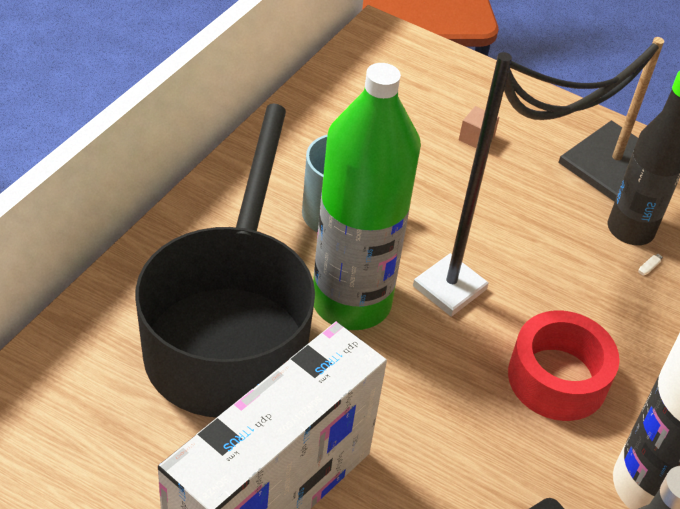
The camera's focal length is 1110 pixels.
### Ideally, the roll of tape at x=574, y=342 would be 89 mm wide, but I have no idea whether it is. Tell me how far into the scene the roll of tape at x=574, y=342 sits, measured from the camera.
1188 mm

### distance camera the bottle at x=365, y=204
1042 mm

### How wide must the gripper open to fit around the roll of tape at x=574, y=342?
105 mm

